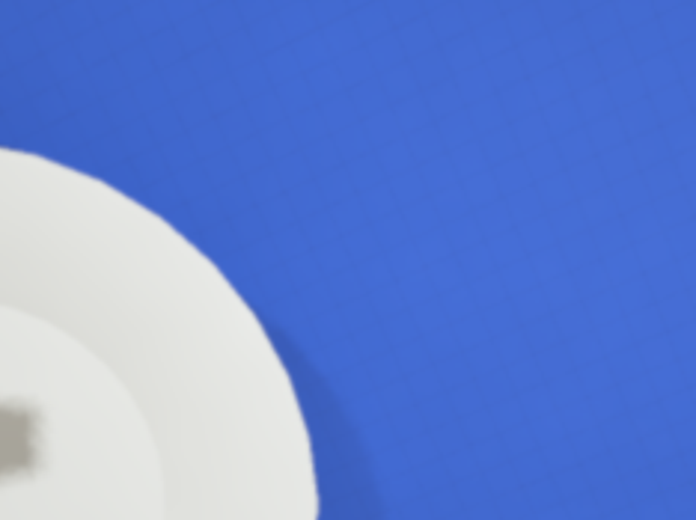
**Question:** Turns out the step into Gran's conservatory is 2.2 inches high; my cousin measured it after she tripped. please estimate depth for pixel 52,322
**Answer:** 11.4 inches

